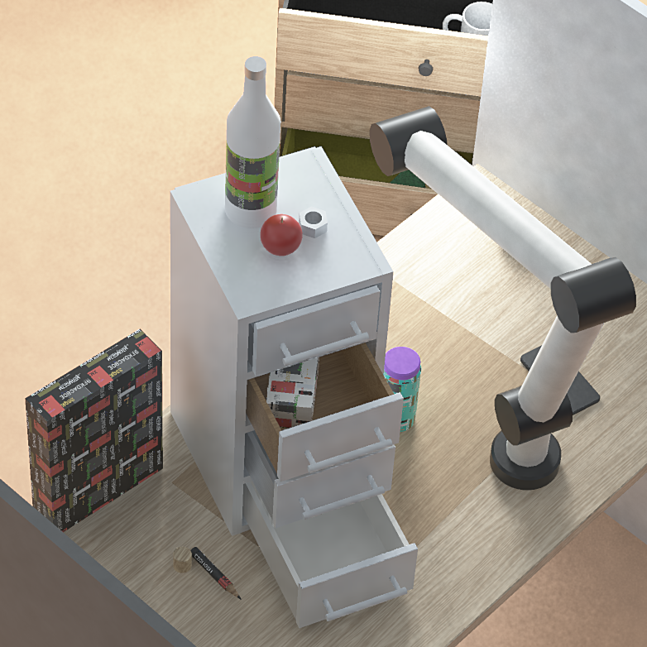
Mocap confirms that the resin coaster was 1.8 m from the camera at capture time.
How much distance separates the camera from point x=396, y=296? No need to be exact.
approx. 4.6 m
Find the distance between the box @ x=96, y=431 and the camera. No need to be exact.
approx. 4.1 m
